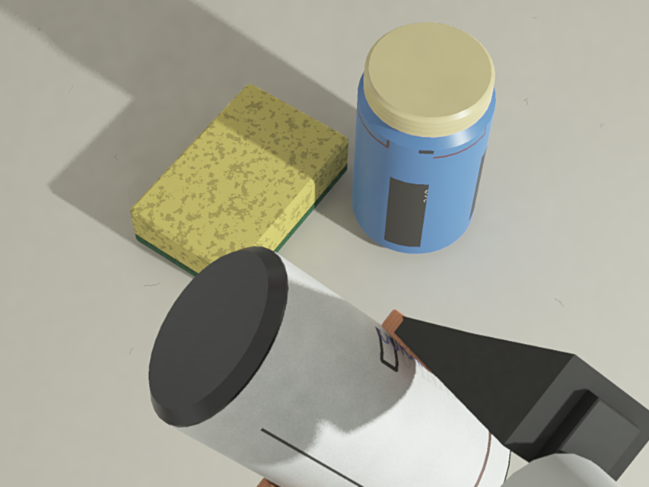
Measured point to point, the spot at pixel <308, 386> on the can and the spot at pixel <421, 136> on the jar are 23.4 cm apart.
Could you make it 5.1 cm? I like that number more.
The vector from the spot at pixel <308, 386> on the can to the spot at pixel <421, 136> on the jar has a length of 23.4 cm.
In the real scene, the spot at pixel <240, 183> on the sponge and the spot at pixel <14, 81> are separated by 17.4 cm, point to point.
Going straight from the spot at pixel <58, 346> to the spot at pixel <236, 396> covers 30 cm.
